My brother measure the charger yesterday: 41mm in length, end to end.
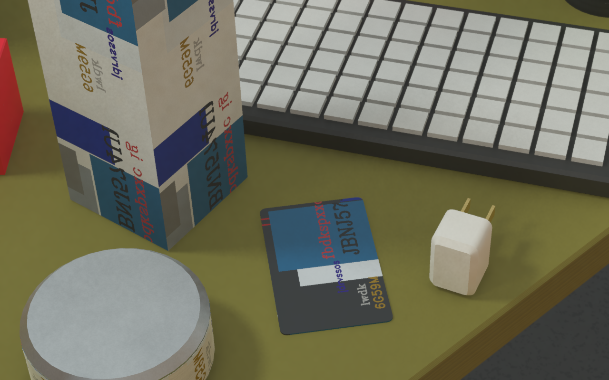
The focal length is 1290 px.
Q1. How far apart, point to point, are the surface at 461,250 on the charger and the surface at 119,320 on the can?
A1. Roughly 145mm

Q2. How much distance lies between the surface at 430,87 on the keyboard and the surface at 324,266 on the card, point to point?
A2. Roughly 121mm

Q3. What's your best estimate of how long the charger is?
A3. 41mm

